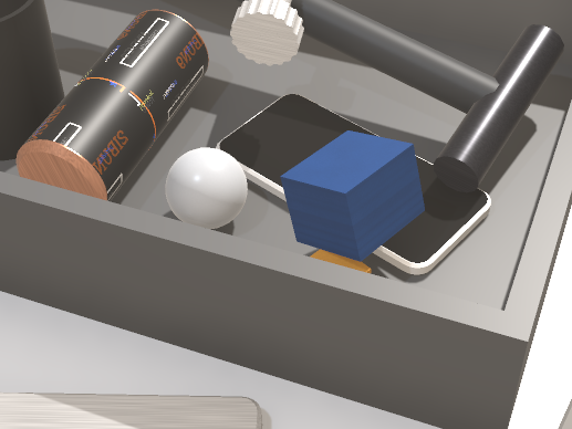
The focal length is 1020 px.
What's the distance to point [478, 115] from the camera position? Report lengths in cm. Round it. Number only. 55
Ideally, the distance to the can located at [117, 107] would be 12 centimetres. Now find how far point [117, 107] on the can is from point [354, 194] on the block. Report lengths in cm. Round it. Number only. 15
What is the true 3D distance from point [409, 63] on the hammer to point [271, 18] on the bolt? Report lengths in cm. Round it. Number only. 8
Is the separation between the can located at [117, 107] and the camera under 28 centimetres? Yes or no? no
